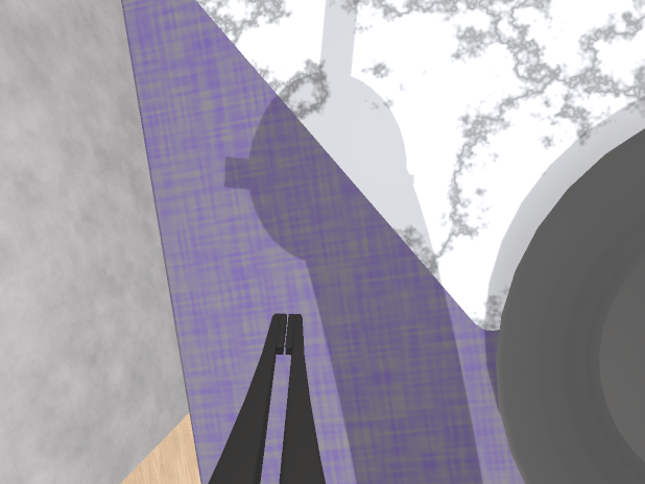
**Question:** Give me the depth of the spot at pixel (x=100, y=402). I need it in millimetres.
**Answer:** 512 millimetres

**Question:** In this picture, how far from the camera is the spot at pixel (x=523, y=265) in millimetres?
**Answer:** 180 millimetres

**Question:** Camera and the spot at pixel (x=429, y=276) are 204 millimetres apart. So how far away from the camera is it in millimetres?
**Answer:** 204 millimetres

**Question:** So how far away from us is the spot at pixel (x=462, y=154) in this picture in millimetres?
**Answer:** 199 millimetres

